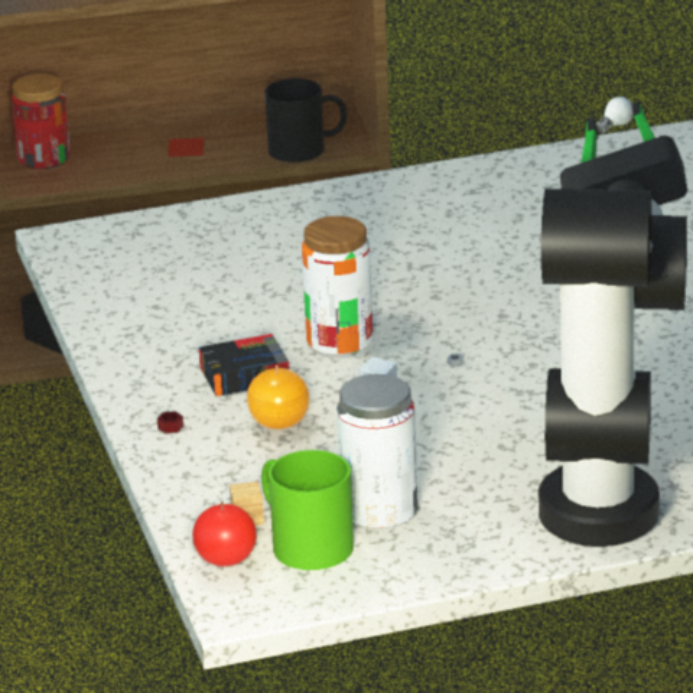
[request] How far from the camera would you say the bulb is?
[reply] That's 3.66 meters.
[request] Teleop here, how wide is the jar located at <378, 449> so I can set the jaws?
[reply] Looks like 0.08 meters.
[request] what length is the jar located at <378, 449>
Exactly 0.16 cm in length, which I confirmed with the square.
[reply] That 0.16 cm doesn't fit this picture. I'd estimate 0.16 meters.
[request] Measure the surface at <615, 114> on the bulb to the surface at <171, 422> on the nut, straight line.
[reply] 0.6 meters
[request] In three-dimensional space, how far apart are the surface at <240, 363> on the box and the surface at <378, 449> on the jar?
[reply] Close to 0.36 meters.
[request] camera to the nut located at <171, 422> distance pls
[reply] 3.74 meters.
